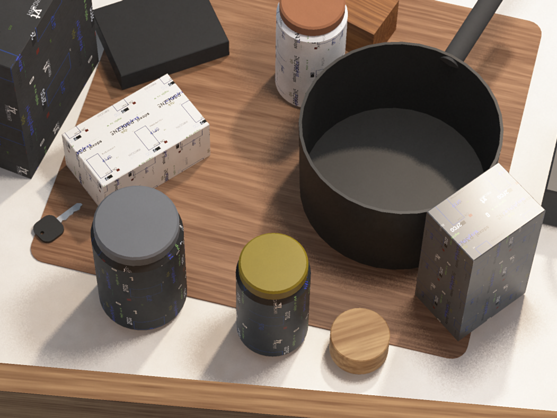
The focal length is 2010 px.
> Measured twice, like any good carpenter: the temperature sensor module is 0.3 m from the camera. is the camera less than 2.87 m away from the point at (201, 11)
yes
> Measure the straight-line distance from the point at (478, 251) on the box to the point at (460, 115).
approximately 0.27 m
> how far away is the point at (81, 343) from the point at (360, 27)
approximately 0.44 m
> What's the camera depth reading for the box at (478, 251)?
approximately 1.83 m
